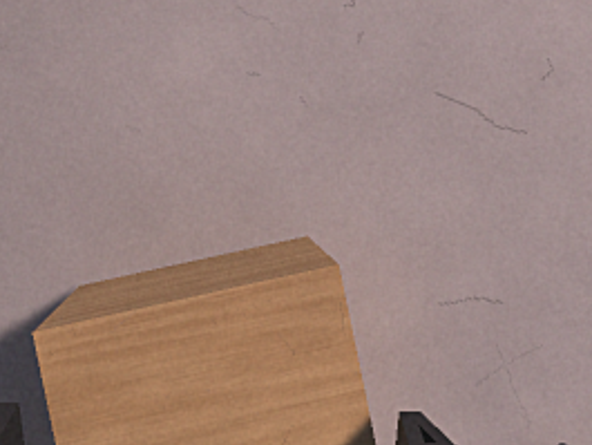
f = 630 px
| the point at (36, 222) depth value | 0.162 metres |
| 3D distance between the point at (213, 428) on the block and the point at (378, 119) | 0.089 metres |
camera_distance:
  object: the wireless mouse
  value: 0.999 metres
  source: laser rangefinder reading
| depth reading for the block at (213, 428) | 0.13 metres |
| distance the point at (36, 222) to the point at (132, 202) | 0.026 metres |
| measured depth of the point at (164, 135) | 0.164 metres |
